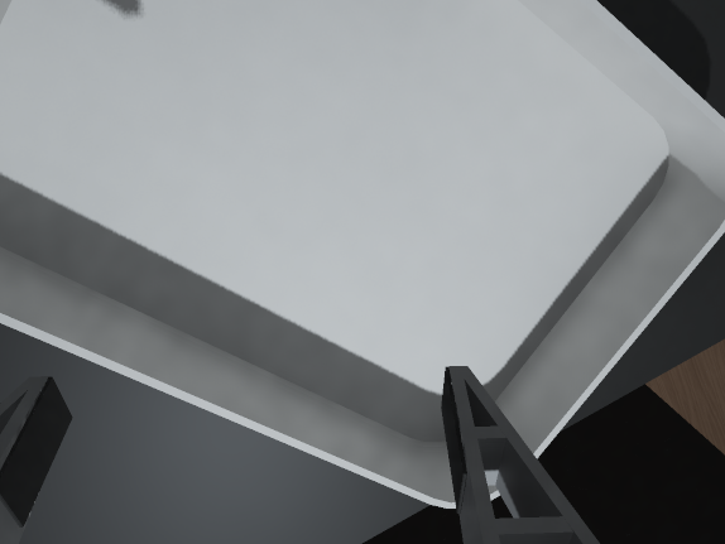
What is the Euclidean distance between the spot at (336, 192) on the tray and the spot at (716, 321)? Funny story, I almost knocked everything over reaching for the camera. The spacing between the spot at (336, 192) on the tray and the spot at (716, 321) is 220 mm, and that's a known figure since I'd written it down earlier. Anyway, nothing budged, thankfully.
From the spot at (336, 192) on the tray to the spot at (716, 321) it is 220 mm.
